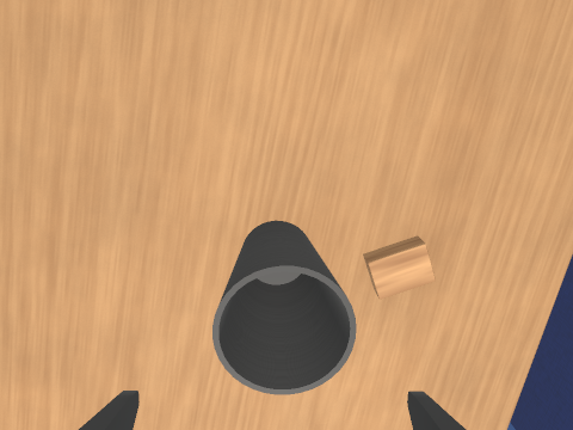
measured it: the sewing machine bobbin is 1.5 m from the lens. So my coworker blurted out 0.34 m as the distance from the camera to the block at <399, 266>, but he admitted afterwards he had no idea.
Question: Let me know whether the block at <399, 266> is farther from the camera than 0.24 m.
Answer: Yes

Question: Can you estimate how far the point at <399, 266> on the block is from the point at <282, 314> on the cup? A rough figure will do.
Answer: 0.08 m

